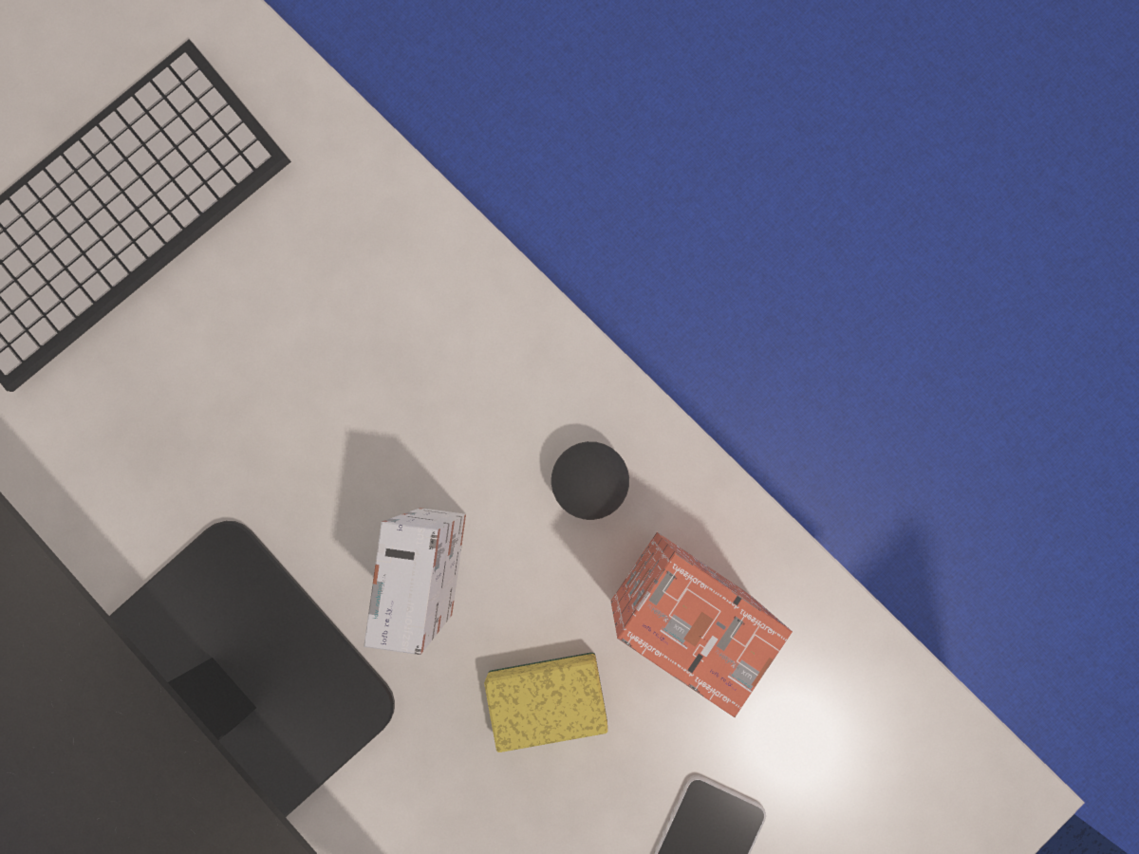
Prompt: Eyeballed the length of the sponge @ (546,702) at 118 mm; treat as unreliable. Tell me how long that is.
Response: about 90 mm

